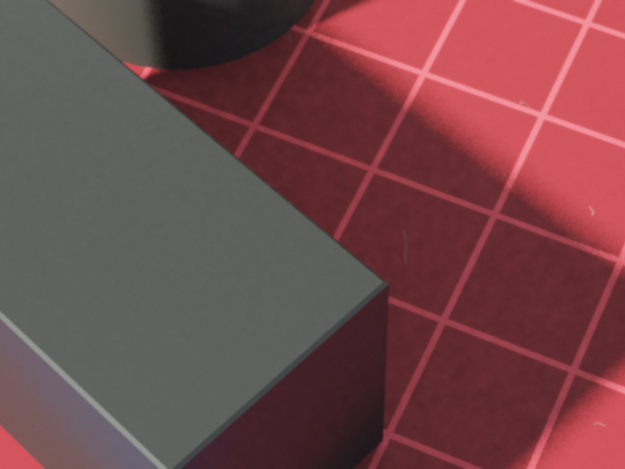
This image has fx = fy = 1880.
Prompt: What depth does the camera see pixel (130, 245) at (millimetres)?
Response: 361

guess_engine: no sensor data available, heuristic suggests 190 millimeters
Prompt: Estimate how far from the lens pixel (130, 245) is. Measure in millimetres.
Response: 361

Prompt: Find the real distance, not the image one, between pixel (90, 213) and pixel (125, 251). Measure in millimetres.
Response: 11

